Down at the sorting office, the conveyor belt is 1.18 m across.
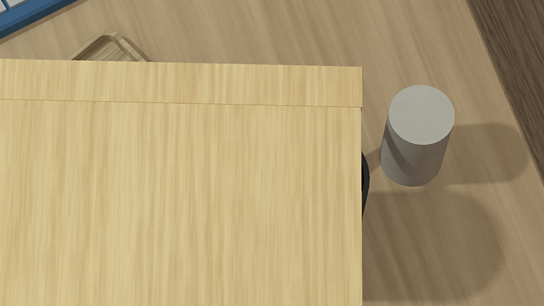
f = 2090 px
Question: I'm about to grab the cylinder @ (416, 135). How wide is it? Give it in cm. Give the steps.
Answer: Depth ~ 122.5 cm
Edges: (385, 127), (446, 144)
Span in pixels = sqrt((446 - 385)**2 + (144 - 127)**2) = 63 px
True span = depth * span in pixels / focal length = 122.5 * 63 / 2090 = 3.7 cm
